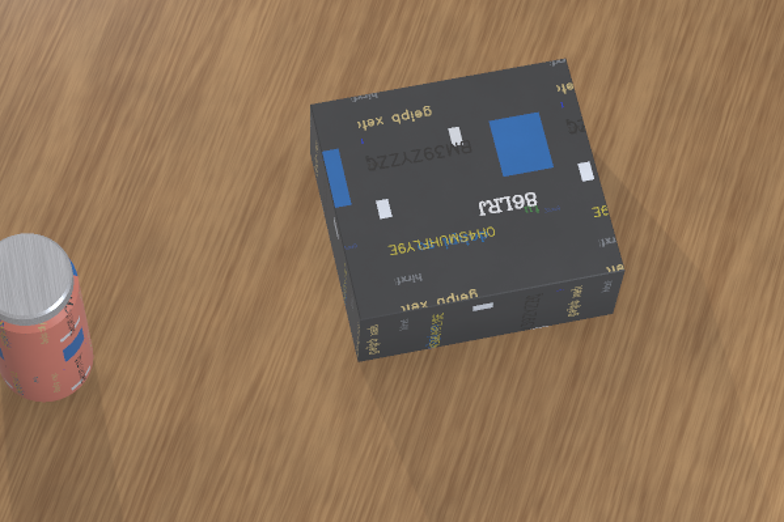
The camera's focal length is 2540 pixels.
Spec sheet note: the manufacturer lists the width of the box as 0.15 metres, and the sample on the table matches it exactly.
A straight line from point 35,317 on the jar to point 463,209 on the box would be 0.25 metres long.
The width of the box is 0.15 metres.
